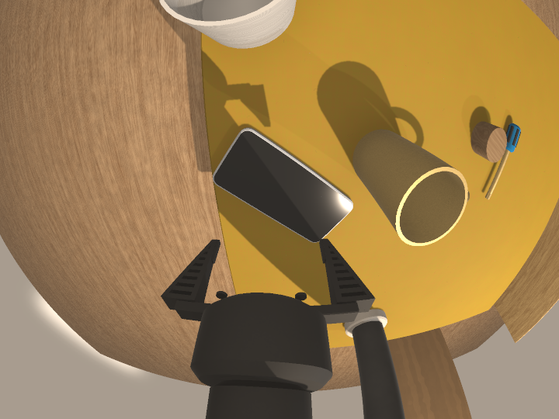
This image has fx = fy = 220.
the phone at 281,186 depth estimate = 233 mm
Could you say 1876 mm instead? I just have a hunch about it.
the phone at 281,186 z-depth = 233 mm
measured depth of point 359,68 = 173 mm
